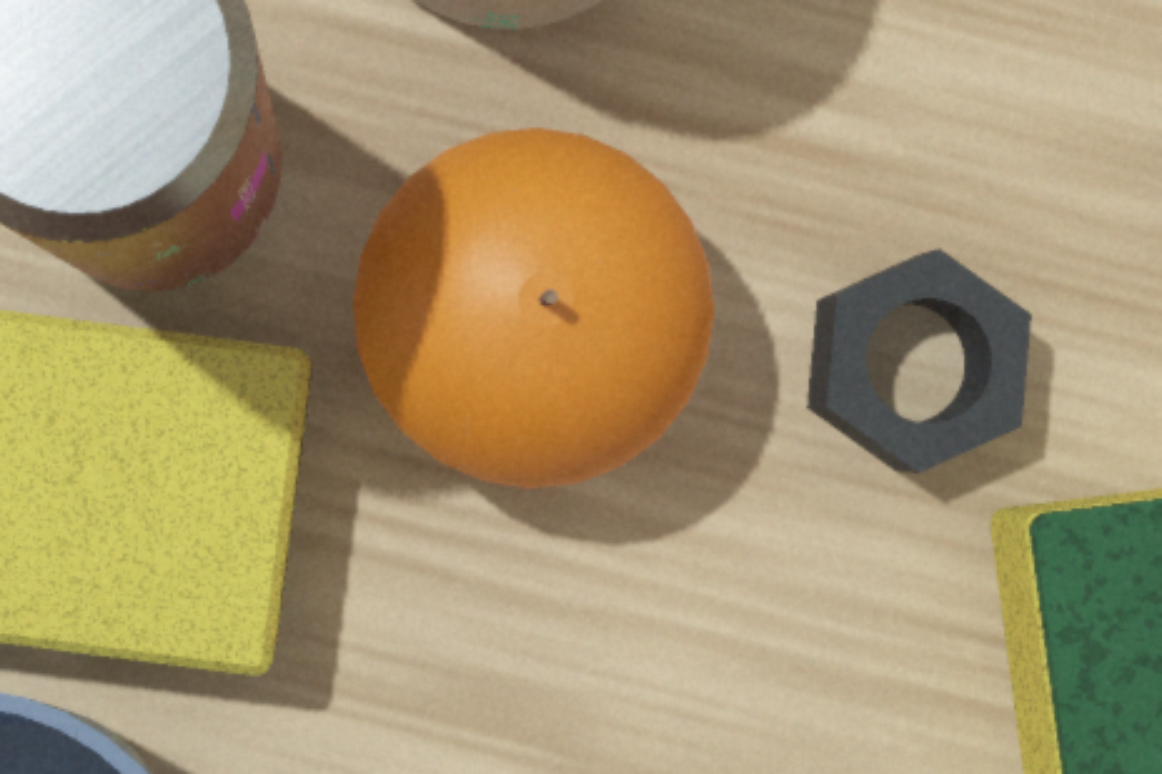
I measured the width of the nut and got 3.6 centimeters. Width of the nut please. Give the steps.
True size ≈ 3.6 cm (as stated)
Answer: 3.6 cm
